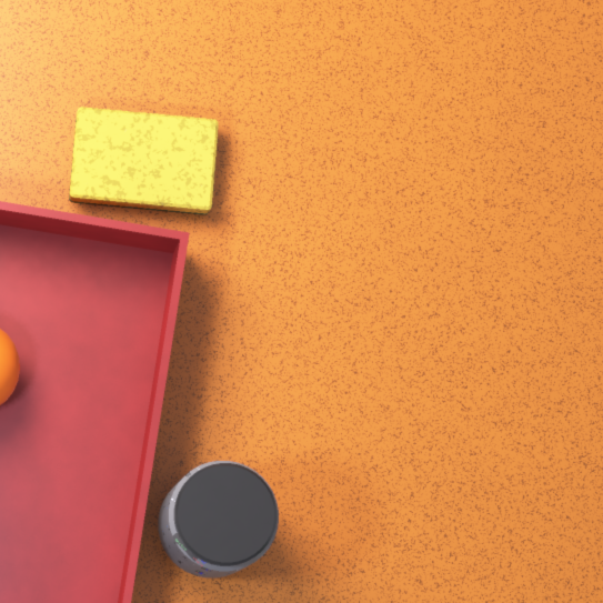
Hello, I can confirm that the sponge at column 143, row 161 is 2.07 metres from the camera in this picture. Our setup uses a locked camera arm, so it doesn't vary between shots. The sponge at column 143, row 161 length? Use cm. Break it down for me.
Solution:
Distance from the camera = 207.0 cm (given)
Endpoints: (72, 154), (214, 167)
Apparent span = sqrt((214 - 72)^2 + (167 - 154)^2) = 143 px
Focal length ≈ 3190 px
Actual span = distance from the camera * apparent span / focal length = 207.0 * 143 / 3190 = 9.3 cm
